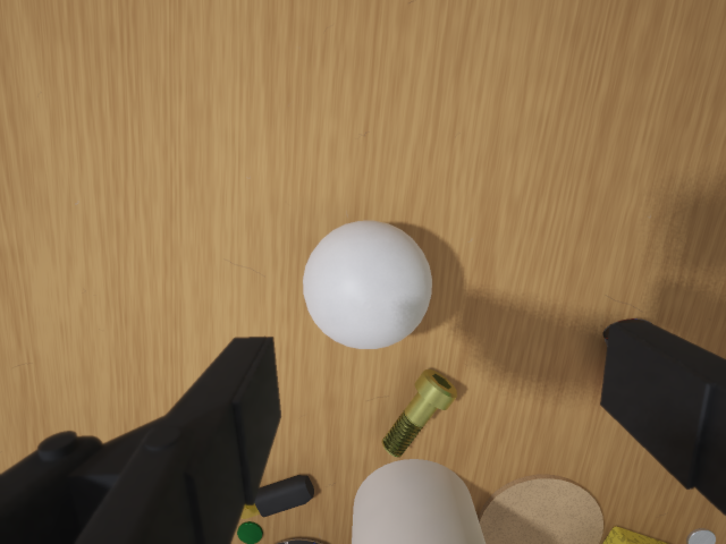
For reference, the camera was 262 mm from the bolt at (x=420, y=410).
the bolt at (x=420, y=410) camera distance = 262 mm
